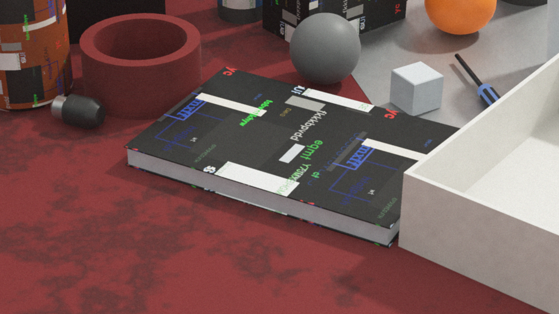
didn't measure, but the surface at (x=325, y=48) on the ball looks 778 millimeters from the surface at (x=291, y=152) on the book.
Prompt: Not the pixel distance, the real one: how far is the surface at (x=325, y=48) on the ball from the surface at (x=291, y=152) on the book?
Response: Approximately 122 millimeters

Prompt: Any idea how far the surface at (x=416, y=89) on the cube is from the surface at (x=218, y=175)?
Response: Approximately 189 millimeters

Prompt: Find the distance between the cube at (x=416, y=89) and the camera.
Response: Approximately 902 millimeters

